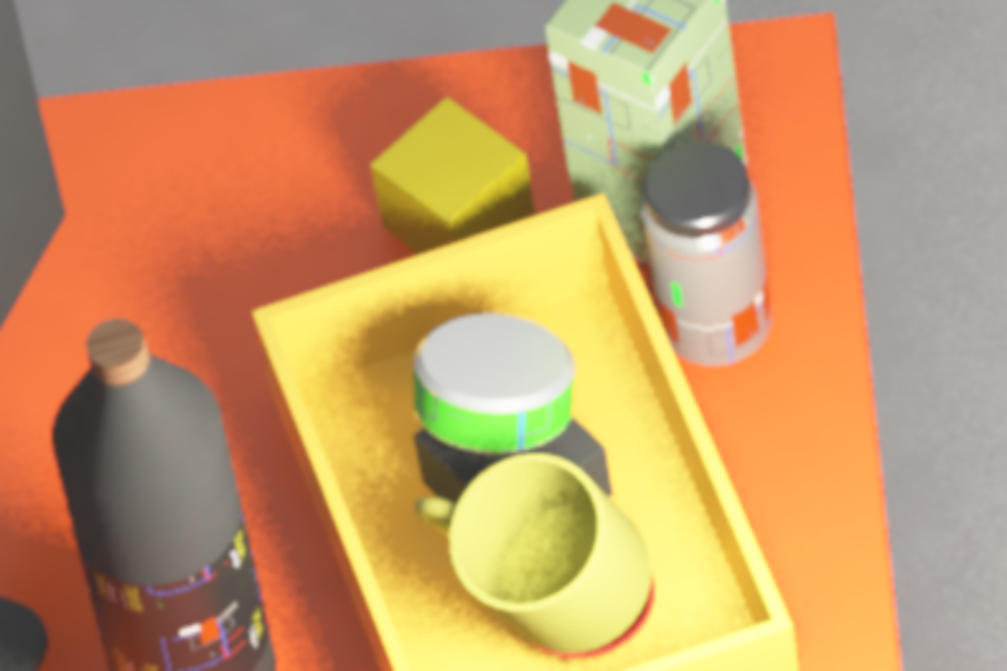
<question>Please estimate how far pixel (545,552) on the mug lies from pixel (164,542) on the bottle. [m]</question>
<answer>about 0.25 m</answer>
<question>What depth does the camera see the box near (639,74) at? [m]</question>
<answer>about 4.52 m</answer>
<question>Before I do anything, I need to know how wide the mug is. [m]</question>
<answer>about 0.11 m</answer>
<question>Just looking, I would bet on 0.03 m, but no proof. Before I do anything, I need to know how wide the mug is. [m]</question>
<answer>about 0.11 m</answer>
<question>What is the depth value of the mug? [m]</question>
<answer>about 4.52 m</answer>
